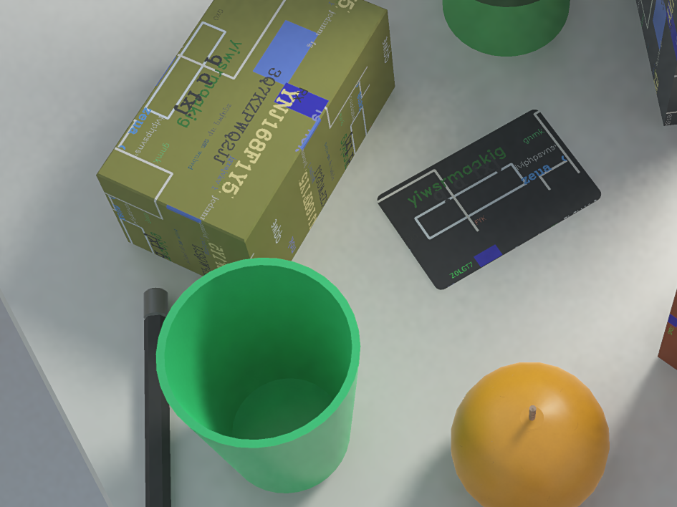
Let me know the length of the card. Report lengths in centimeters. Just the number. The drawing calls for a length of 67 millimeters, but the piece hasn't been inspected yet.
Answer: 8.6
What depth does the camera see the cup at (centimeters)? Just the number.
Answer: 62.2
